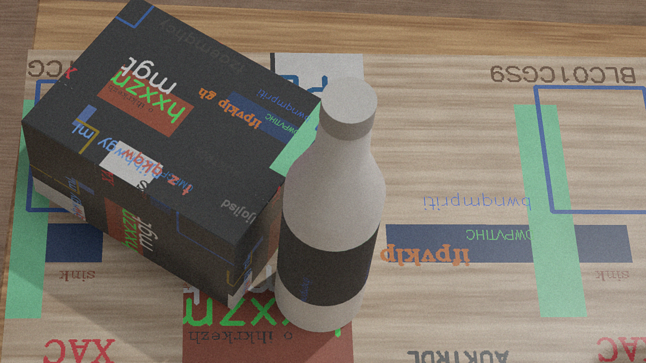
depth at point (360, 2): 208.5 cm
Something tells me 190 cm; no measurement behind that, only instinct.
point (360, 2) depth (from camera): 208.5 cm
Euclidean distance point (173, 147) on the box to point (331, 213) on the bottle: 13.8 cm
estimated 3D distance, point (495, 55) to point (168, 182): 30.5 cm
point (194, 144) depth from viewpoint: 88.4 cm
